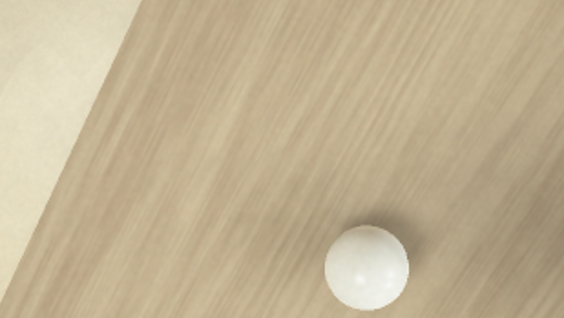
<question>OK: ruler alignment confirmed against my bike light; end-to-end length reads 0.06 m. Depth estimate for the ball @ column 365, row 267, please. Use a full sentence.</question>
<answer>In camera coordinates, the ball @ column 365, row 267 has a depth of 0.216 m.</answer>
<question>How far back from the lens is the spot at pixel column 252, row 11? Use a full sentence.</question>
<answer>Measured from the camera, the spot at pixel column 252, row 11 is 0.223 m away.</answer>
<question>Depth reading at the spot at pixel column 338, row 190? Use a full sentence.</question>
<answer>Along the camera's viewing axis, the spot at pixel column 338, row 190 is 0.237 m out.</answer>
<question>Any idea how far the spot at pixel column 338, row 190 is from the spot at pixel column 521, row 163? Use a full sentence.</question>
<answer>Taking depth into account, the spot at pixel column 338, row 190 and the spot at pixel column 521, row 163 are 0.06 m apart.</answer>
